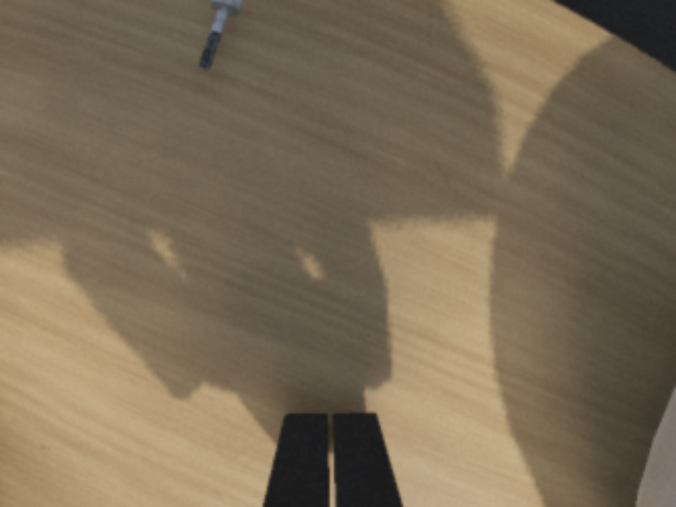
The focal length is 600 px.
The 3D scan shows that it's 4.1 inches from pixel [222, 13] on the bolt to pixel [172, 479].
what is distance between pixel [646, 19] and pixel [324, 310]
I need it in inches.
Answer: 22.8
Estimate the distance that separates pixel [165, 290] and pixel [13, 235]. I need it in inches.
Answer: 1.6
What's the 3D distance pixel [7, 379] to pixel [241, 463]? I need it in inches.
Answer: 2.3
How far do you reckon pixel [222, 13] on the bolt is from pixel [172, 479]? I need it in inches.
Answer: 4.1
